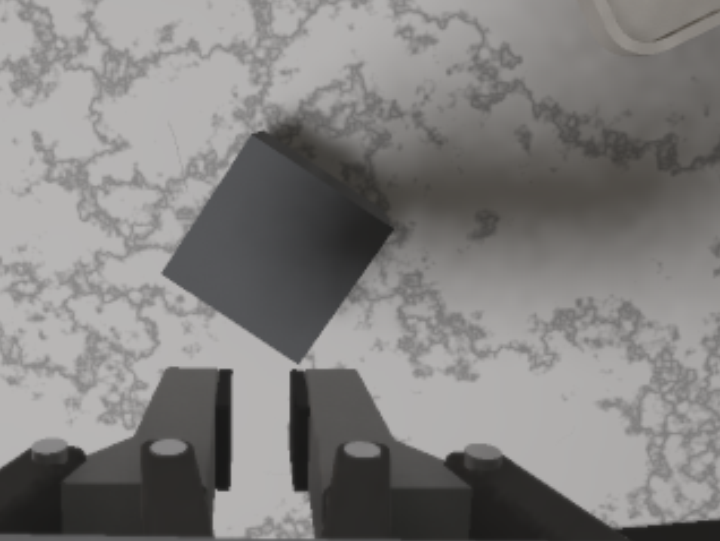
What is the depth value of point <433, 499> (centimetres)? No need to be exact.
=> 11
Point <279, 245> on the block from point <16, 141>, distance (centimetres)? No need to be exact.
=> 11
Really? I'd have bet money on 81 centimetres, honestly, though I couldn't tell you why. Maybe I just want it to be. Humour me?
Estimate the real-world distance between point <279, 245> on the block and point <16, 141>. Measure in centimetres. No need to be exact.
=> 11
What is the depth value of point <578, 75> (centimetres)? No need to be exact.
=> 28
